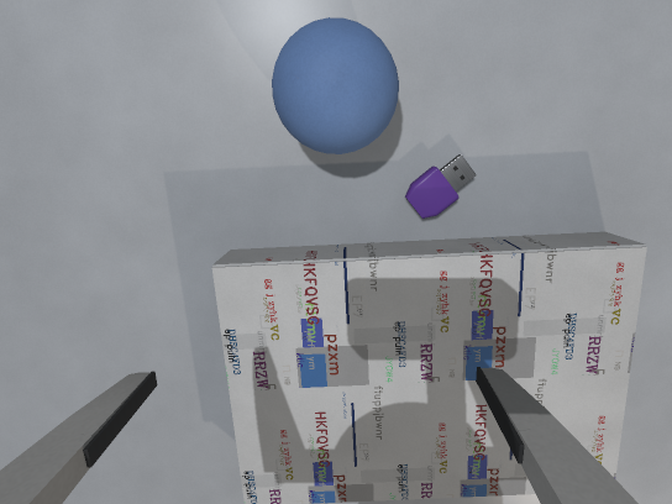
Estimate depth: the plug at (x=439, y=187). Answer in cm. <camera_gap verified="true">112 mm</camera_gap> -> 11.2
